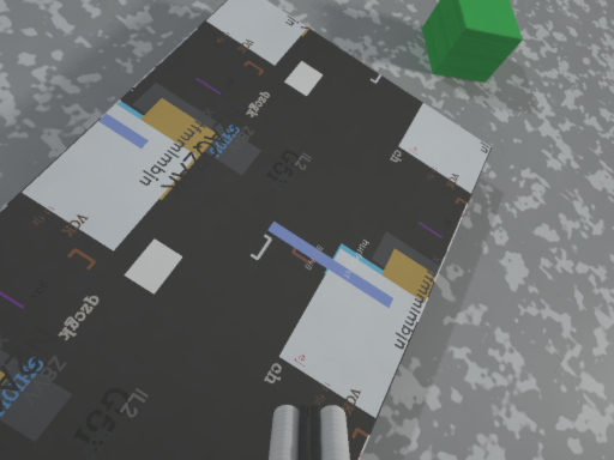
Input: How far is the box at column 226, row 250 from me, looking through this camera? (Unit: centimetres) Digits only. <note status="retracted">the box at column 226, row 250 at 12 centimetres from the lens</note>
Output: 17.5
